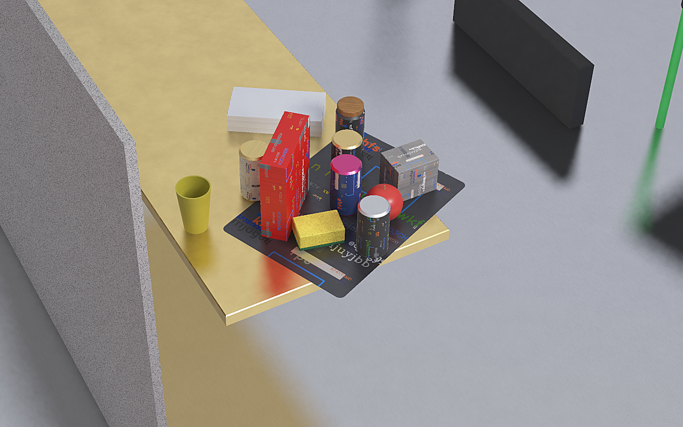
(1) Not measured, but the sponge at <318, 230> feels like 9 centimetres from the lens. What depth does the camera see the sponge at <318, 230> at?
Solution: It's 268 centimetres away.
